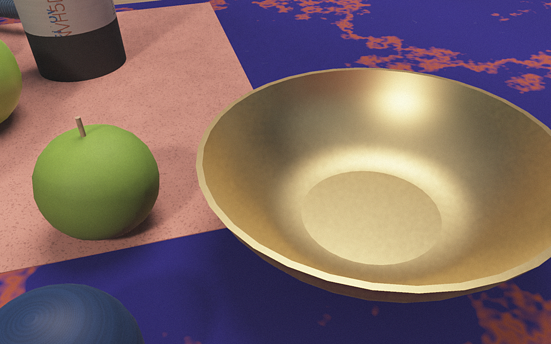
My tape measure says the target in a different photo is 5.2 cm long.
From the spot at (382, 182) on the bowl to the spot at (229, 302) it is 11.4 cm.
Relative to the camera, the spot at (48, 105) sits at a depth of 36.5 cm.
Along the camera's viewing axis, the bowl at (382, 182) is 27 cm out.
